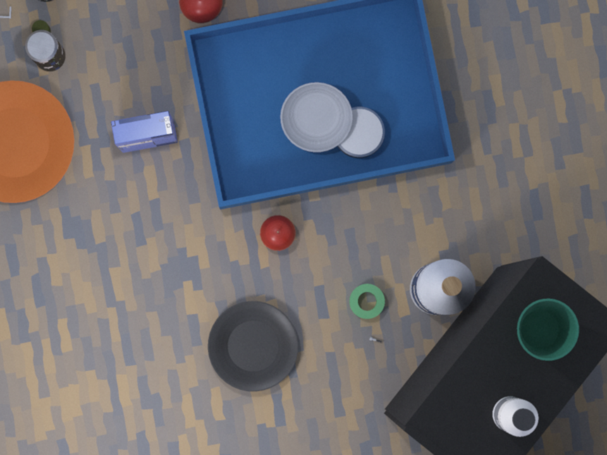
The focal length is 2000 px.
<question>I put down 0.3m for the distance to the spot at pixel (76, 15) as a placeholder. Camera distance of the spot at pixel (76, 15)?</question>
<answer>3.4m</answer>
